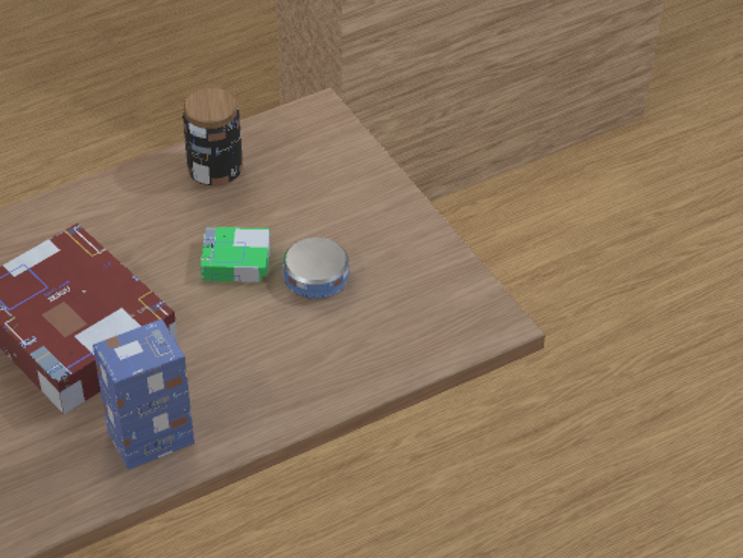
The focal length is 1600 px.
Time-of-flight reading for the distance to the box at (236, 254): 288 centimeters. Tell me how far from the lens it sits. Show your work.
Depth = 288.0 cm (given)
There's nothing to calculate: the depth is 288.0 cm.
